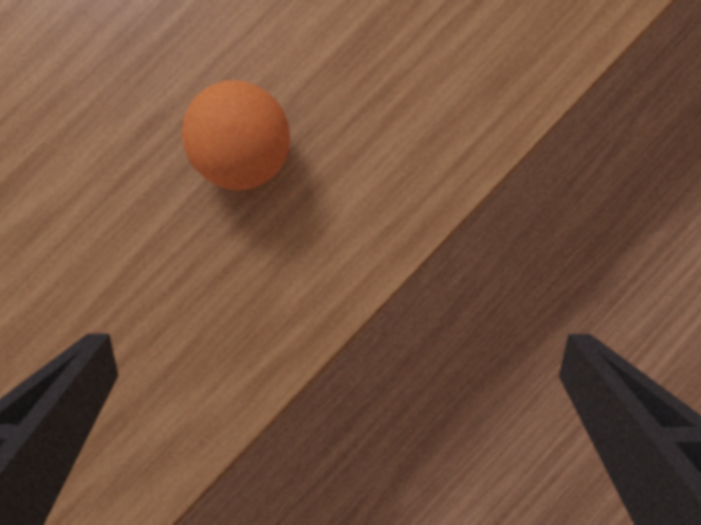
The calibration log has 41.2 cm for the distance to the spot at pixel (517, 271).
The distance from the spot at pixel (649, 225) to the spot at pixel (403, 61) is 19.3 cm.
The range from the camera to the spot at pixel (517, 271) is 41.2 cm.
